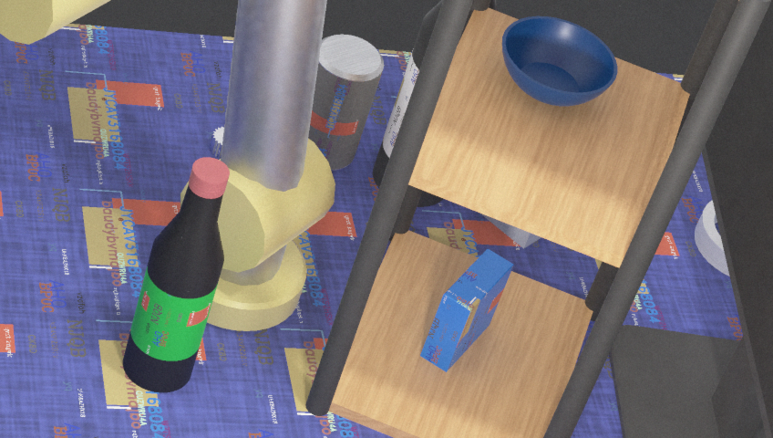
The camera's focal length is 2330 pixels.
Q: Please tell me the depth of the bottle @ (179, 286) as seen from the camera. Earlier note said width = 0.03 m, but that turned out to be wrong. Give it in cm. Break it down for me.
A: Physical size ≈ 5.9 cm
Edge pixels: (147, 265), (217, 284)
Size in the image = √((217 - 147)² + (284 - 265)²) = 73 px
Depth = focal length · physical size / size in the image = 2330 · 5.9 / 73 = 188.3 cm
